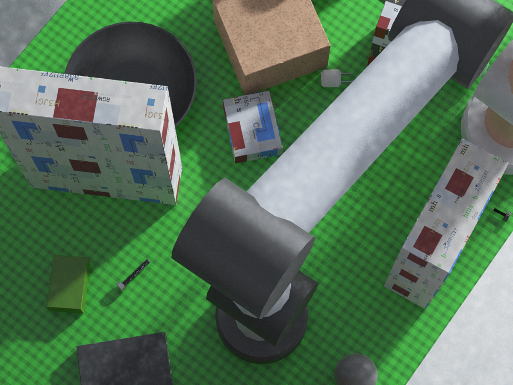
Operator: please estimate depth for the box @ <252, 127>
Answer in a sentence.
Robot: The depth is 1.7 m.
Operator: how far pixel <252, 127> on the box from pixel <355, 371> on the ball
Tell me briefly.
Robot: About 0.4 m, straight-line.
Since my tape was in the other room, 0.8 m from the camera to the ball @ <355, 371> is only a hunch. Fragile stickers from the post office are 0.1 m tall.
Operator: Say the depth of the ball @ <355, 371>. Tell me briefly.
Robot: 1.5 m from the camera.
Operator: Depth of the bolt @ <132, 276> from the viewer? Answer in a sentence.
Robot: The depth is 1.6 m.
